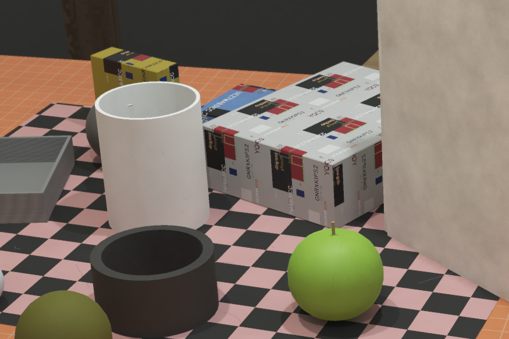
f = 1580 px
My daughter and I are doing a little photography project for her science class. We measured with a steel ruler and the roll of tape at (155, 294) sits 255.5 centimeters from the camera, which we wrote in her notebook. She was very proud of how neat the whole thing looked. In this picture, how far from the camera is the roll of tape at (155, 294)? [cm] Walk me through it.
Distance = 255.5 cm, as given
No estimate is needed, so the answer is 255.5 cm.
